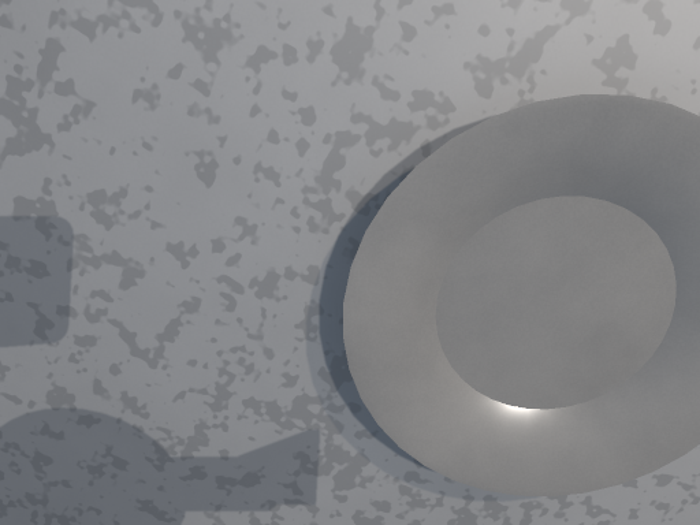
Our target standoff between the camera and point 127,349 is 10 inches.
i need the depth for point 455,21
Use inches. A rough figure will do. ~7 inches
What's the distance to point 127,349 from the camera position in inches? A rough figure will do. ~8 inches
